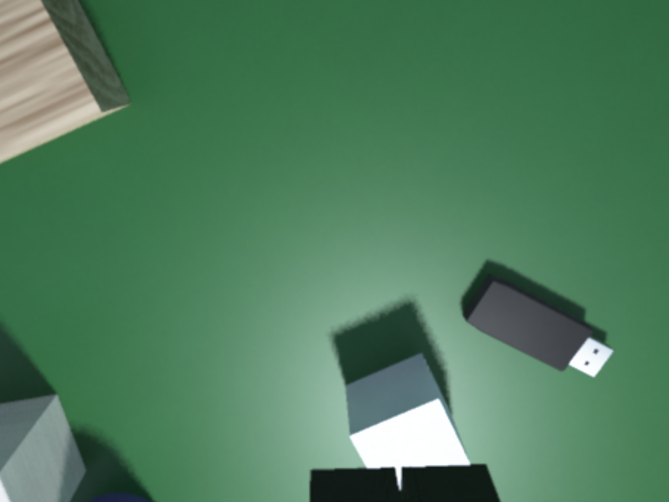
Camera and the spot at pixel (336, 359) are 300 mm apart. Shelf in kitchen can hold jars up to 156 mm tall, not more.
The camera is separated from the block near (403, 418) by 263 mm.
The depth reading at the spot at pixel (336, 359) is 300 mm.
